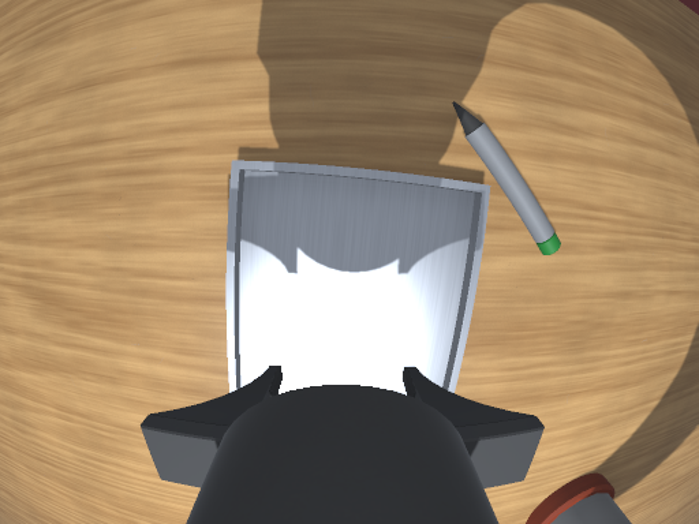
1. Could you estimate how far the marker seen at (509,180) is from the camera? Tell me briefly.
Its depth is about 15 cm.
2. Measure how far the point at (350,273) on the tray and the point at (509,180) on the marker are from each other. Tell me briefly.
Roughly 9 cm.
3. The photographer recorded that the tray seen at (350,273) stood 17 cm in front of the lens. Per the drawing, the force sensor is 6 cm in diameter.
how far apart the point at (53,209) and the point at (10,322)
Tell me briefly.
It comes to 11 cm.
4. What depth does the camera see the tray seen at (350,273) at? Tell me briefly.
17 cm.
